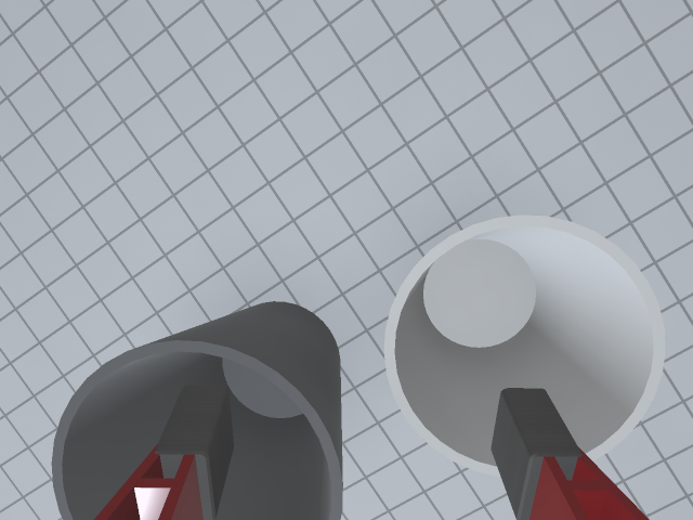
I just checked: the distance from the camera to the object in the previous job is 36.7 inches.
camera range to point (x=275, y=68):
8.5 inches
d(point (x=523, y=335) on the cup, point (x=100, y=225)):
7.5 inches
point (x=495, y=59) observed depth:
8.1 inches
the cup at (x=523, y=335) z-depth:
8.3 inches
